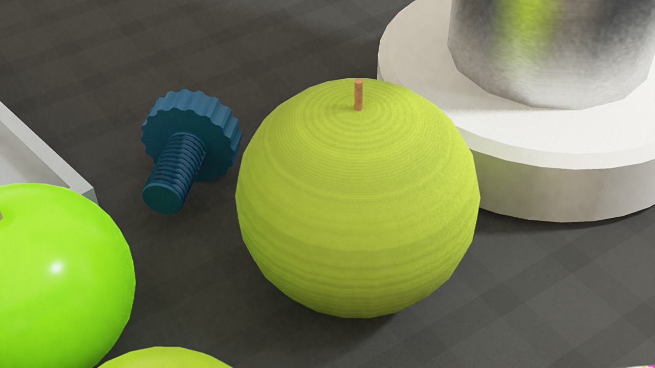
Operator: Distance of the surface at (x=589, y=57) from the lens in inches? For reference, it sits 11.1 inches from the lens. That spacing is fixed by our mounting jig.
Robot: 11.1
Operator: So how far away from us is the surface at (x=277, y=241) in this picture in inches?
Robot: 9.2
